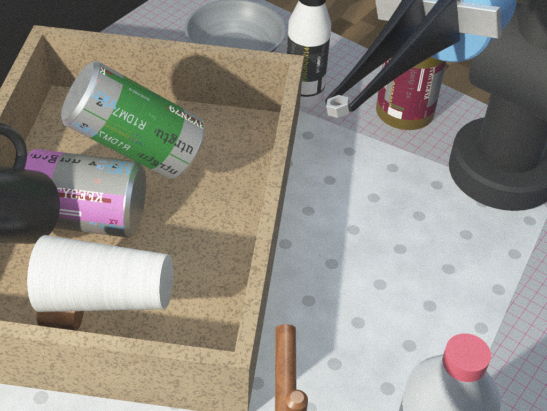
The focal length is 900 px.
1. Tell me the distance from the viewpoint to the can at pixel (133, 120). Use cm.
Around 81 cm
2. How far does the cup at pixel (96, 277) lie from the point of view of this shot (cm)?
Around 73.1 cm
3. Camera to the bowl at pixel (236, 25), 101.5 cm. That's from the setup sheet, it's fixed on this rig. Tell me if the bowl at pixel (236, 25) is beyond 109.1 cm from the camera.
No
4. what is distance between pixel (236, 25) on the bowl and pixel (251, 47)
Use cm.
Around 3.8 cm
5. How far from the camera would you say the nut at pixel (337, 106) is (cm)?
Around 48.2 cm
